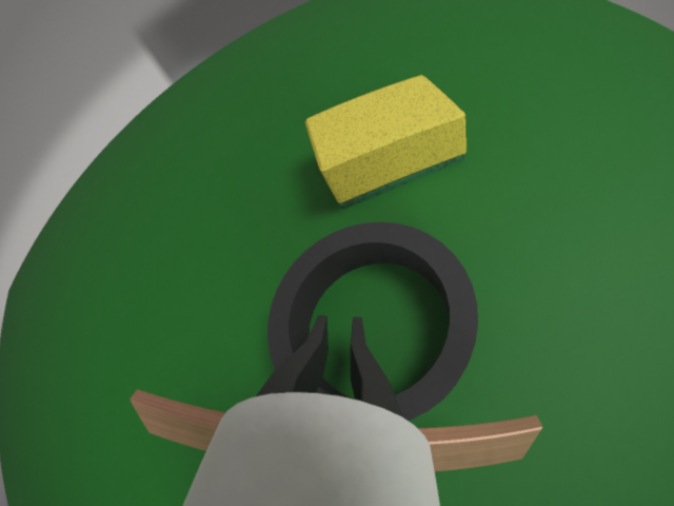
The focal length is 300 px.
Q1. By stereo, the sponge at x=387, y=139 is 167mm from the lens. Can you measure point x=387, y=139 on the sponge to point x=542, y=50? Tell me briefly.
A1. It comes to 277mm.

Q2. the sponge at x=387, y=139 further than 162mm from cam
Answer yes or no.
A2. Yes.

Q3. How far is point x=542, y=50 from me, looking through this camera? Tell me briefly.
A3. The depth is 234mm.

